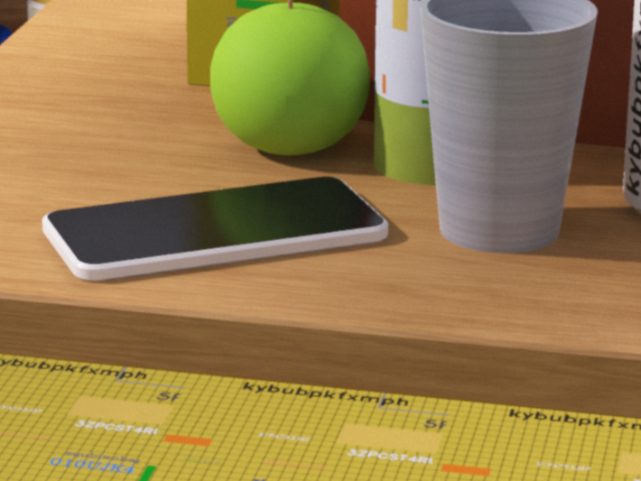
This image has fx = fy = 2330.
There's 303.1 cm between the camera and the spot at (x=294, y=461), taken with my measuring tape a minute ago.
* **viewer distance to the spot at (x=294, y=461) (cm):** 303.1
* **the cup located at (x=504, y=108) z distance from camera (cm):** 136
